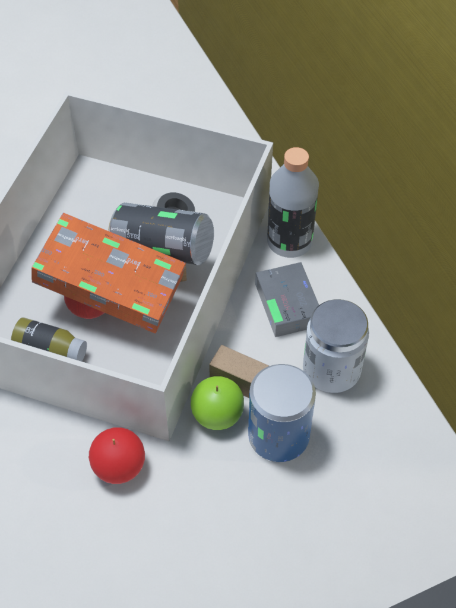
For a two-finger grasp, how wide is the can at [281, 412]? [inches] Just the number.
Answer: 2.8
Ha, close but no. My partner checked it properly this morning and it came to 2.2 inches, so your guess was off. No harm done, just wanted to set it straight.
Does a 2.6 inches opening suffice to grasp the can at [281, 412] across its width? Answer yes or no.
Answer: Yes.
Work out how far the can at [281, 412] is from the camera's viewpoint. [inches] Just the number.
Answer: 32.9
